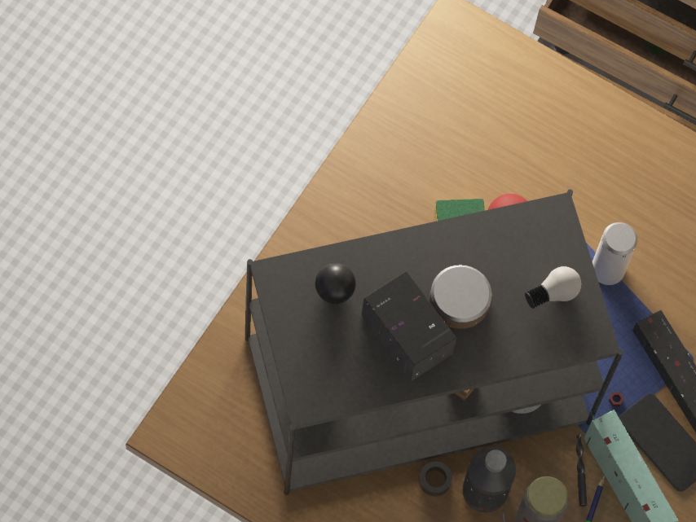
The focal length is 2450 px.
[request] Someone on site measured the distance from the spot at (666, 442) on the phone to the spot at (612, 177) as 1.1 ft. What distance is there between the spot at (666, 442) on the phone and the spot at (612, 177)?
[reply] 1.1 ft, going by the figure you gave.
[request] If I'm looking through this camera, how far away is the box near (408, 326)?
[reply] 8.3 ft from the camera.
